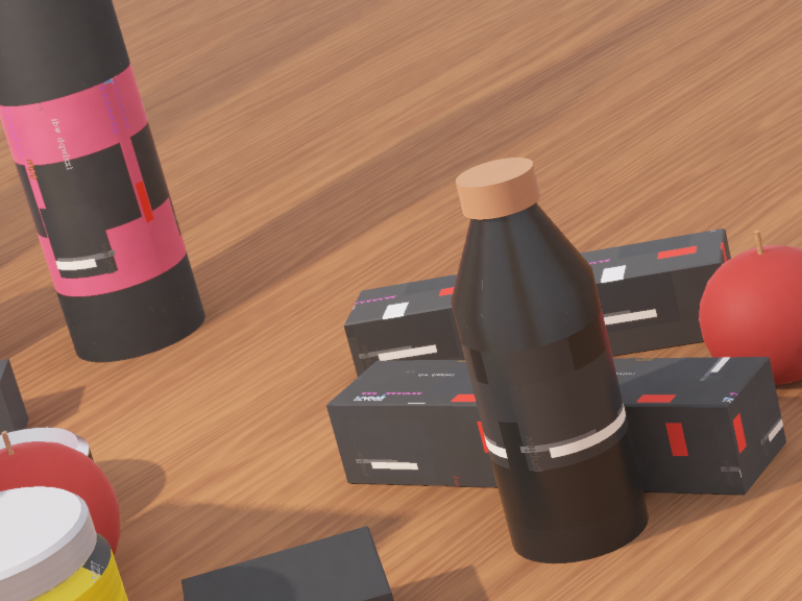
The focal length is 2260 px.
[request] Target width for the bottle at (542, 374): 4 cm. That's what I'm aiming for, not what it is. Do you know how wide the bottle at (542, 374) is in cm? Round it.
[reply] It measures about 5 cm.
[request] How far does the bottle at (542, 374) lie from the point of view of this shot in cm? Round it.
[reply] Maybe 86 cm.
